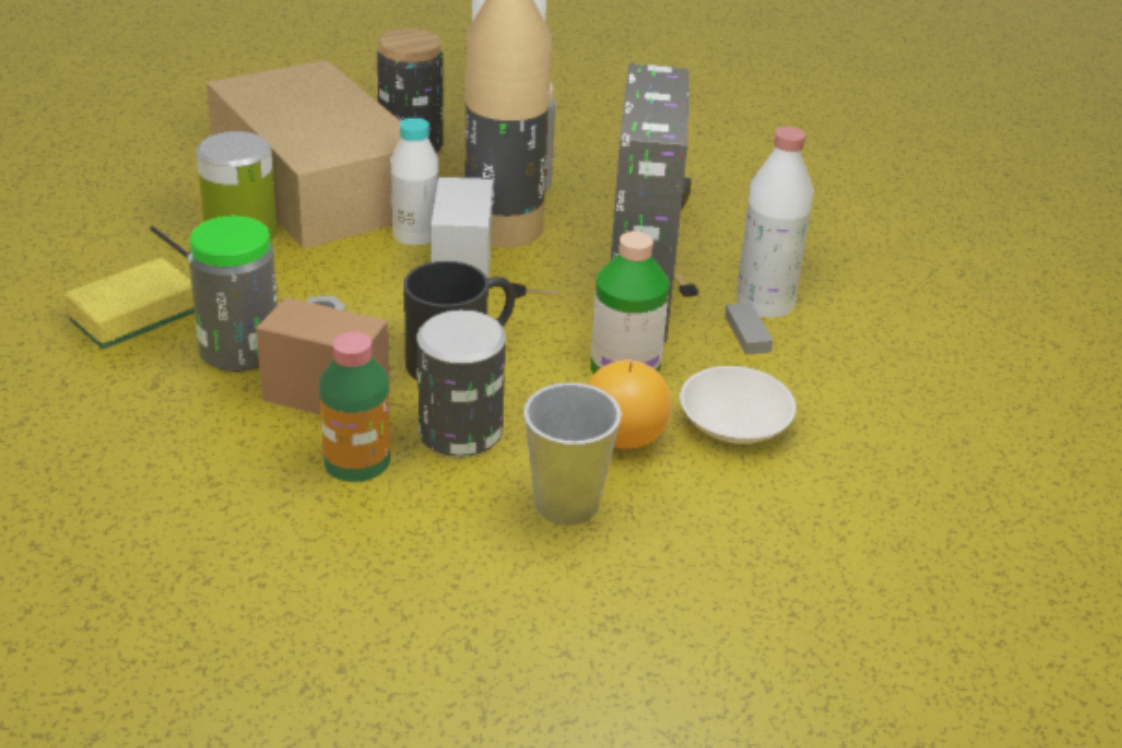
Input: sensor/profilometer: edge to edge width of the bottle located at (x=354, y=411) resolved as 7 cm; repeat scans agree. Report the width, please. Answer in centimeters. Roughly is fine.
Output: 7 cm
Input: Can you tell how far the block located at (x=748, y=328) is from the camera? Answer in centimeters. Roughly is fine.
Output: 175 cm
